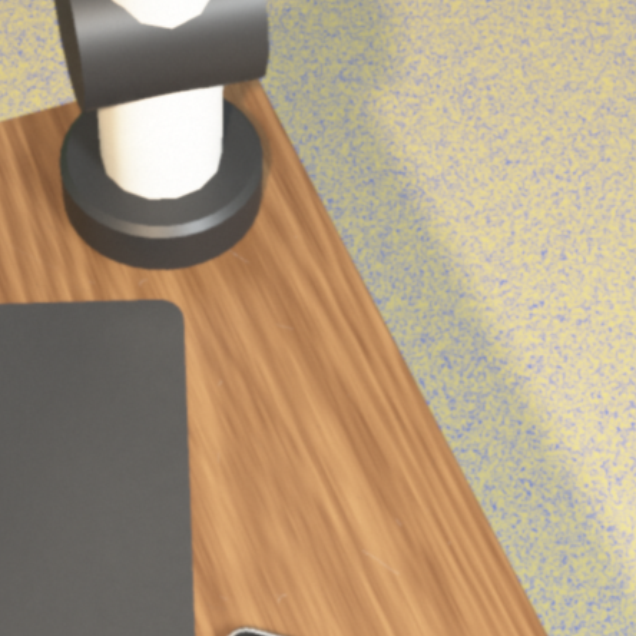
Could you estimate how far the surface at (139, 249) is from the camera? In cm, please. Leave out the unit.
93.1
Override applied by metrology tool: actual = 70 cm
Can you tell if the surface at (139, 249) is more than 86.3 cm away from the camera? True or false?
false
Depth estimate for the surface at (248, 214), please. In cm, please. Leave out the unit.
71.4
